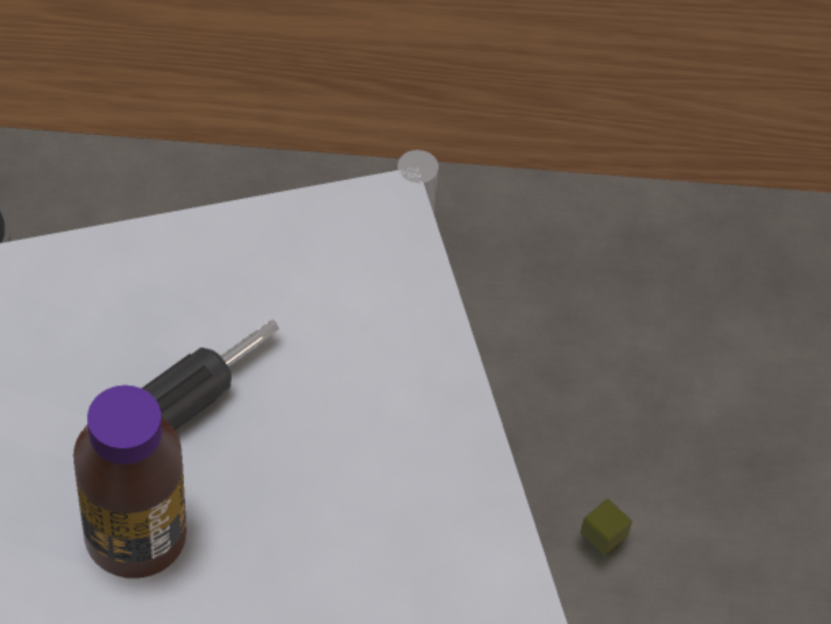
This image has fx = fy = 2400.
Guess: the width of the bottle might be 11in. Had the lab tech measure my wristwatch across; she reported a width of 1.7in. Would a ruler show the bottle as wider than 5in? No
